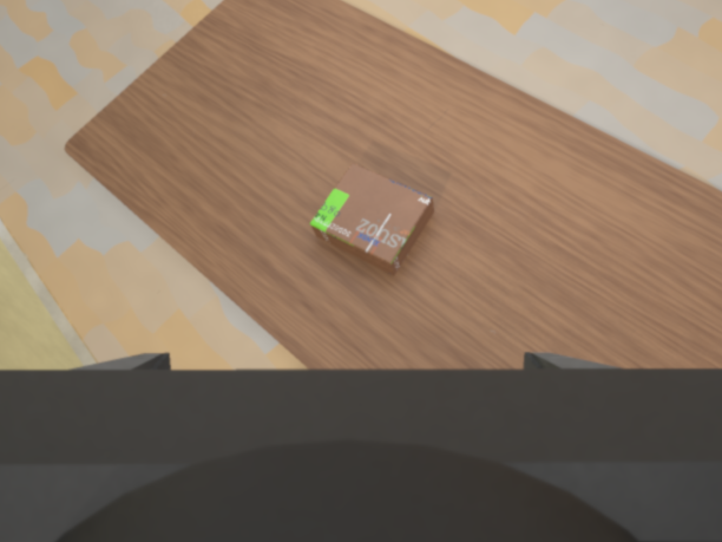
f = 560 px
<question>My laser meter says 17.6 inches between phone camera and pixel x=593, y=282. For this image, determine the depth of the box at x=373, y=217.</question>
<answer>That's 18.7 inches.</answer>
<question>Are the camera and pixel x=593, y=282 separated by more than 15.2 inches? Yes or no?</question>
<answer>Yes.</answer>
